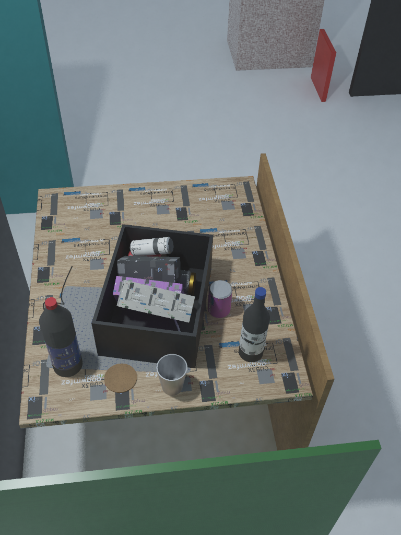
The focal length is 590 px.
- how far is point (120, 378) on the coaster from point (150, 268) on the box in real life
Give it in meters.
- Just about 0.34 m.
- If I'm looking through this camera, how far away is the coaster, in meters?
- It's about 1.75 m away.
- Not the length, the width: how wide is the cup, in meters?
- It's about 0.08 m across.
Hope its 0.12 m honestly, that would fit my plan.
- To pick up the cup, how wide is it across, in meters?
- Approximately 0.08 m.
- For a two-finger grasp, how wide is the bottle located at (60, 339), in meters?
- 0.08 m or so.
